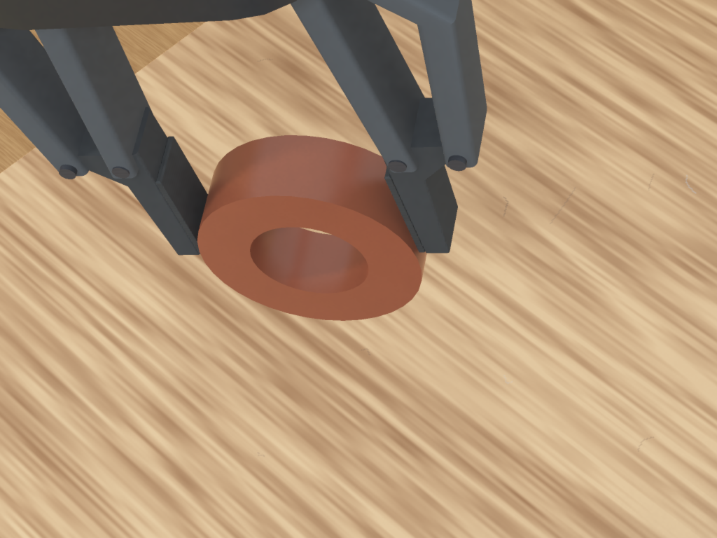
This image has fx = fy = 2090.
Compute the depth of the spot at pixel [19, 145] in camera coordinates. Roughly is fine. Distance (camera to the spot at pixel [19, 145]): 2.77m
2.77m.
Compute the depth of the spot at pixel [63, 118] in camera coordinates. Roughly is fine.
Approx. 0.66m.
